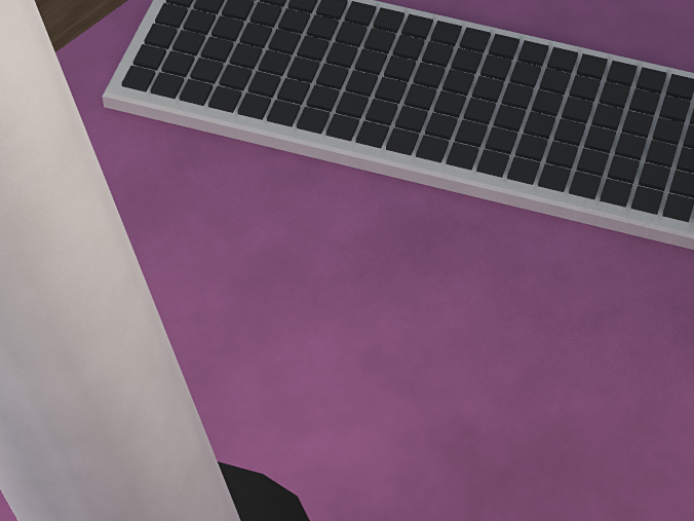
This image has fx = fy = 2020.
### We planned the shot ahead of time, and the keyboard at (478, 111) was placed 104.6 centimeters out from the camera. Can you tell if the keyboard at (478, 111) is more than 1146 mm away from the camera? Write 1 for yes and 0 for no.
0

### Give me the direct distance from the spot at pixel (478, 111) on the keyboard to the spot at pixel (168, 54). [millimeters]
167 mm

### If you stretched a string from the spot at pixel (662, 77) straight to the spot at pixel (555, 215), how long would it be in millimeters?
103 mm

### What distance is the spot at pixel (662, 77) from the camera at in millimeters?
1060 mm

